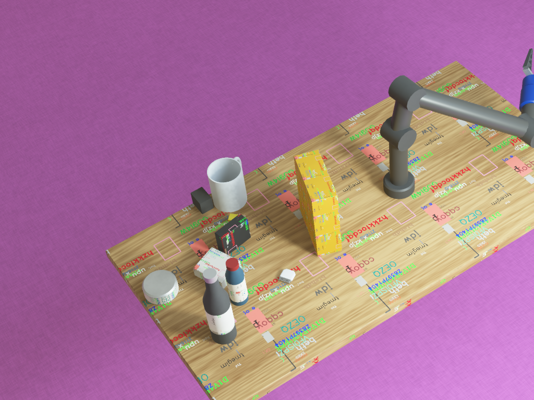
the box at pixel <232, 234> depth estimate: 2.54m.
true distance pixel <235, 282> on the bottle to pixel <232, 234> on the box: 0.18m.
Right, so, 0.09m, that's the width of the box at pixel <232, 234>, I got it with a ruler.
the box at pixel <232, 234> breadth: 0.09m.
